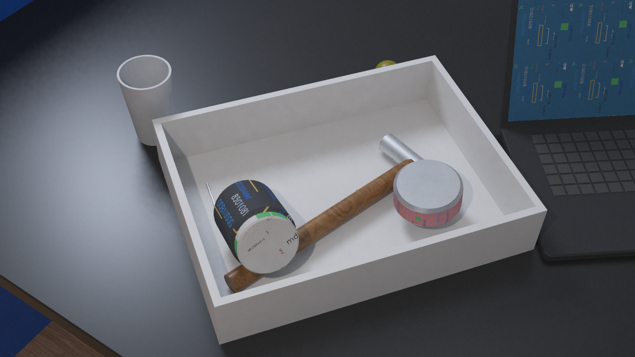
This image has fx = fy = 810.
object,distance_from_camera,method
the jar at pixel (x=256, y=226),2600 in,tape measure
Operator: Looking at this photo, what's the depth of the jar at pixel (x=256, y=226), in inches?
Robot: 2600 in can't be right. It looks like about 35 in.
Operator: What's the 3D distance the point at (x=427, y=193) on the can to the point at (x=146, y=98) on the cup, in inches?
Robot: It comes to 14.7 in.
